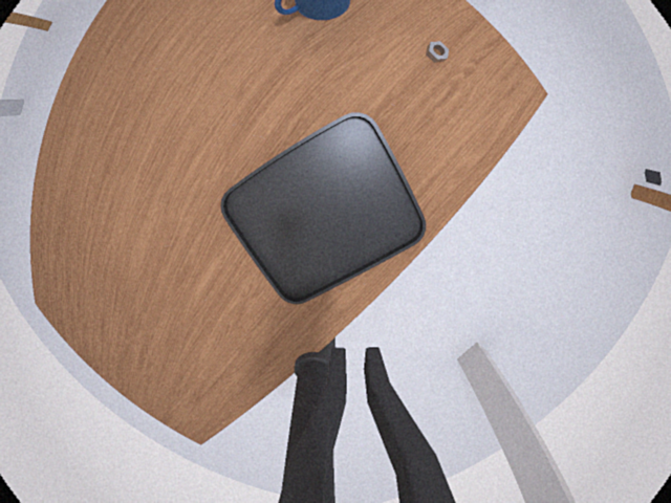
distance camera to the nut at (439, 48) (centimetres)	28.5
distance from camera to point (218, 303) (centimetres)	44.7
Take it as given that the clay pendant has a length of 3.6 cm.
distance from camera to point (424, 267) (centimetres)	133.1
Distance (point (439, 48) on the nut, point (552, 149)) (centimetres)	146.5
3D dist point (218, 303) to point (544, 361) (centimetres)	284
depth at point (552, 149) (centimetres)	106.7
